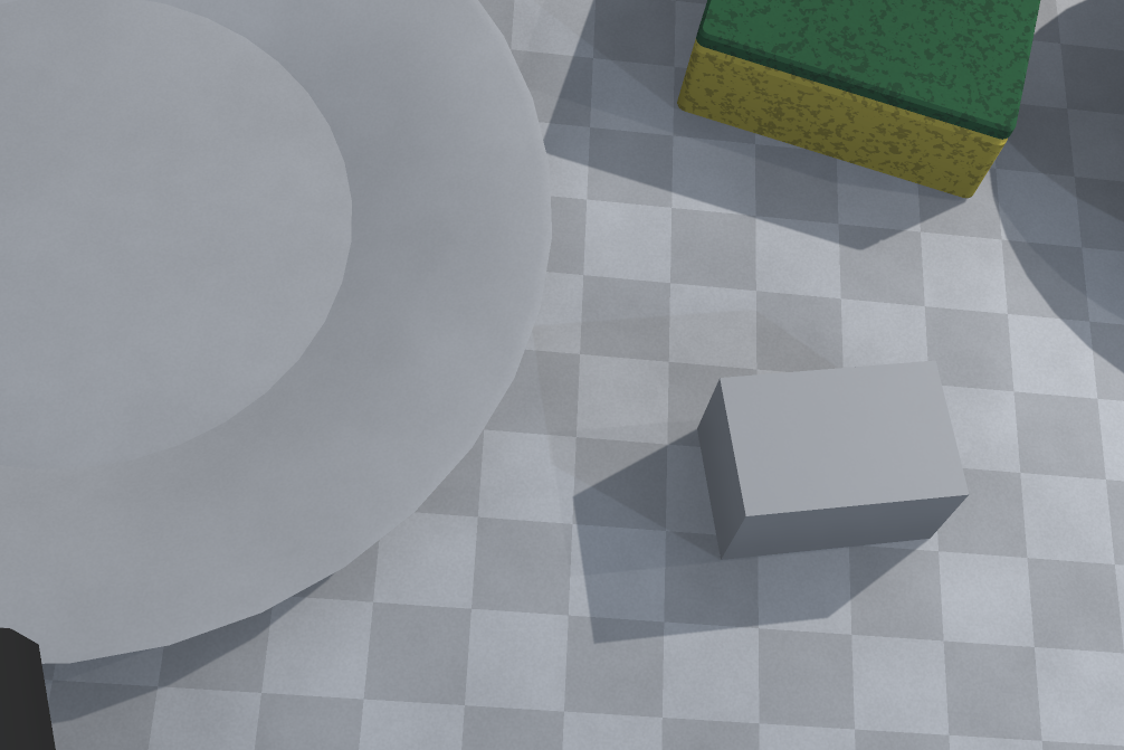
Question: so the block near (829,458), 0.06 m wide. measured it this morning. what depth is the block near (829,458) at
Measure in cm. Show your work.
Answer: True size ~ 6.0 cm (from the question)
Edge pixels: (705, 470), (956, 444)
Size in pixels = sqrt((956 - 705)**2 + (470 - 444)**2) = 252 px
Focal length ~ 1700 px
Distance = focal length * true size / size in pixels = 1700 * 6.0 / 252 = 40.5 cm
